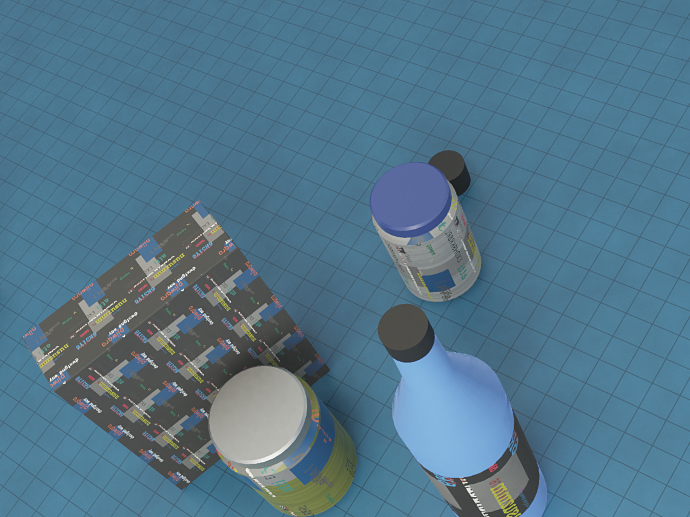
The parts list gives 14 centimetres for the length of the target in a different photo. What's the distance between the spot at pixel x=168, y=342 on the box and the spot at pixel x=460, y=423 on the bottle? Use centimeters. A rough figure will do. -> 25
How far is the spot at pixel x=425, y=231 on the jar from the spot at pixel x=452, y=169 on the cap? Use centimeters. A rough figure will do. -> 15
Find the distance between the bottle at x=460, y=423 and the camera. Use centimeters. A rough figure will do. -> 69
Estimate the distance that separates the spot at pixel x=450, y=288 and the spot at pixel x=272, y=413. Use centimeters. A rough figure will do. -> 21
